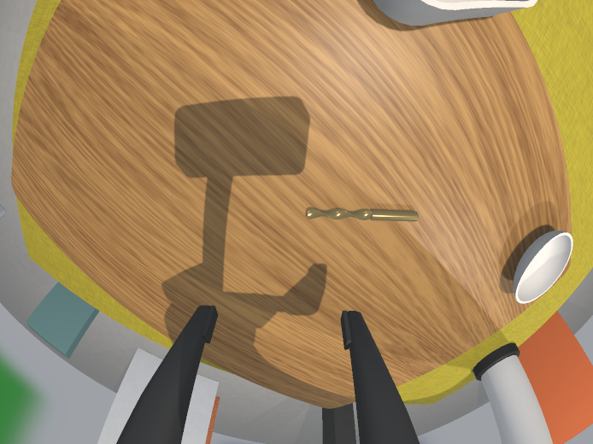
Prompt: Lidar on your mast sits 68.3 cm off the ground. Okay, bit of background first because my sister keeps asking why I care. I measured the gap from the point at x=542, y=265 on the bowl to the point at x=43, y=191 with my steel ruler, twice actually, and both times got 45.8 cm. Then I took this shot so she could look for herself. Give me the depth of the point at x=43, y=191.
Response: 13.3 cm

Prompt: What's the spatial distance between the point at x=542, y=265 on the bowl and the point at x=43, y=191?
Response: 45.8 cm

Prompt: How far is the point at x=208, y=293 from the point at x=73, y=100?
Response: 17.1 cm

